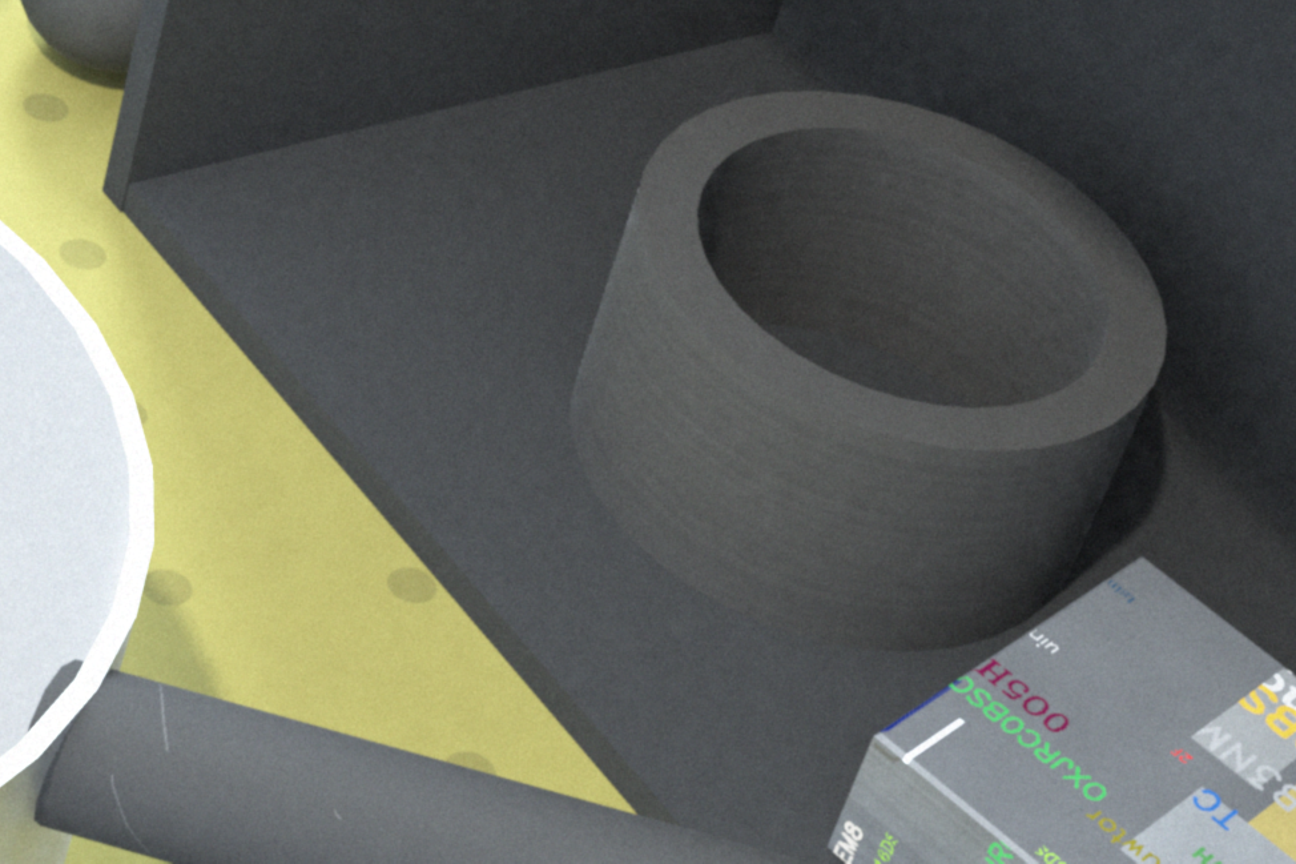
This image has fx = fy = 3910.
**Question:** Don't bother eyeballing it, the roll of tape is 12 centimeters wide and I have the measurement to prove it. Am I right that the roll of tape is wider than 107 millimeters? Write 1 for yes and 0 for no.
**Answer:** 1

